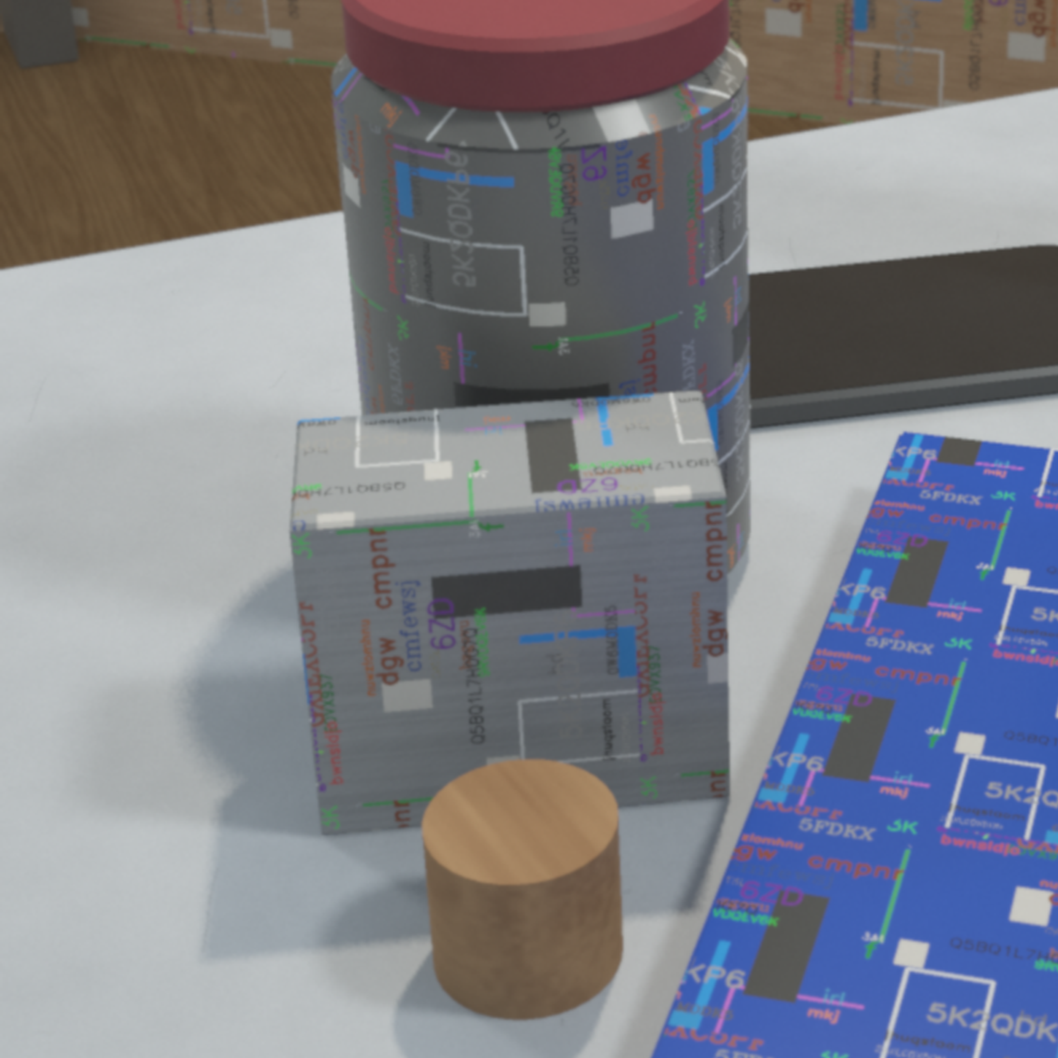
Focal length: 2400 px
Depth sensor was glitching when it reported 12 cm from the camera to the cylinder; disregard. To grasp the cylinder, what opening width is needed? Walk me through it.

Depth ≈ 40.2 cm
Edges: (428, 894), (620, 884)
Apparent span = √((620 − 428)² + (894 − 884)²) = 192 px
True span = depth × apparent span / focal length = 40.2 × 192 / 2400 = 3.2 cm
